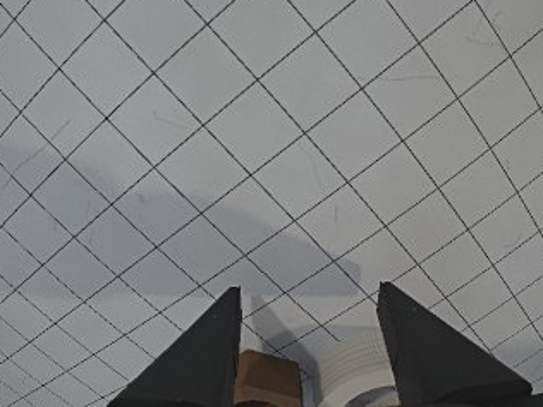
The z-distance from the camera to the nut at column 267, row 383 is 15.3 centimetres.
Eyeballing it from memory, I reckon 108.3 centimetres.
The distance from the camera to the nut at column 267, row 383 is 15.3 centimetres.
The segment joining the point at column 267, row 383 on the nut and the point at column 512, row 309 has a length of 8.9 centimetres.
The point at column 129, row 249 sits 14.5 centimetres from the camera.
